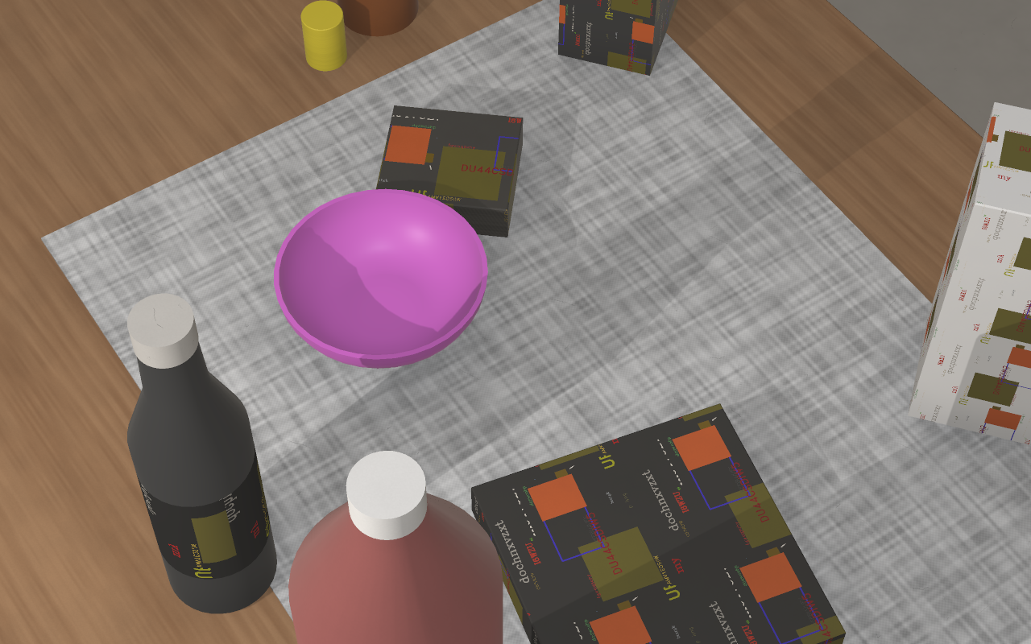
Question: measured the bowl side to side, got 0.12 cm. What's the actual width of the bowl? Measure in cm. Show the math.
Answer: 0.12 cm can't be right, so I'll go by the picture.
Distance: about 112.0 cm
Edges: (274, 278), (486, 278)
Apparent span = 486 - 274 = 212 px
Focal length: about 1900 px
Actual span = distance * apparent span / focal length = 112.0 * 212 / 1900 = 12.5 cm
